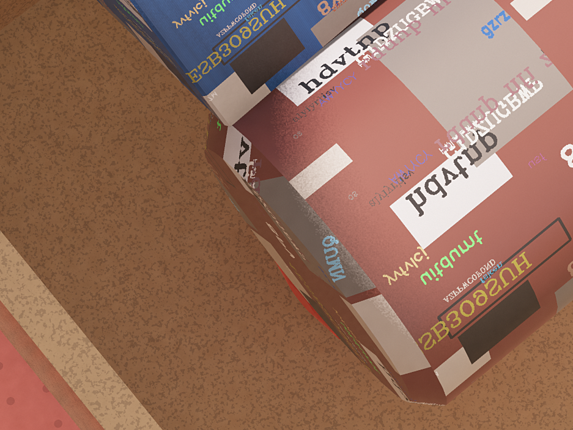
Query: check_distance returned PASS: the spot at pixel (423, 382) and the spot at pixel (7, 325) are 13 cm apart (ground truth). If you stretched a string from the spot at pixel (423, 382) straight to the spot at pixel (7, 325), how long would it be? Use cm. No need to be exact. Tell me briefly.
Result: No need to estimate: it's 13 cm.
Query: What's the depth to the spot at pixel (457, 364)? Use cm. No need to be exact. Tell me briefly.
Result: 58 cm from the camera.
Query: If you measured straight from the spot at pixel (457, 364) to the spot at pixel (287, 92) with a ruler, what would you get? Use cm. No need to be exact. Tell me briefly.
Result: 8 cm
